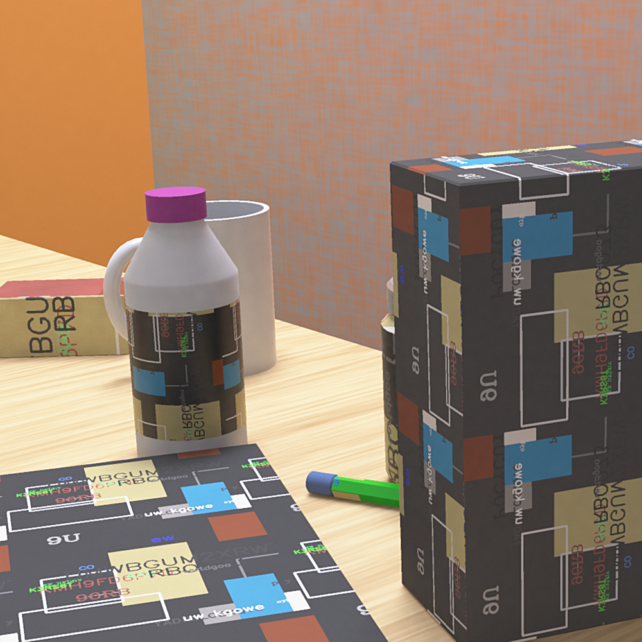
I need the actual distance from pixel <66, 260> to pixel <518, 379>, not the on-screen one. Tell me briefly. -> I get 78.7 cm.
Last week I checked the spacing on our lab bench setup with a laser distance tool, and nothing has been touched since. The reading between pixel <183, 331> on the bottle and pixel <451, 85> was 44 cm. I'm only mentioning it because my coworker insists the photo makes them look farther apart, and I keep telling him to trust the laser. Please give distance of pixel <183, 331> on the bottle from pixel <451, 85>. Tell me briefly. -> Based on your figure, 44 cm.
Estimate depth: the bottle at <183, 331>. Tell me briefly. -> 62.1 cm.
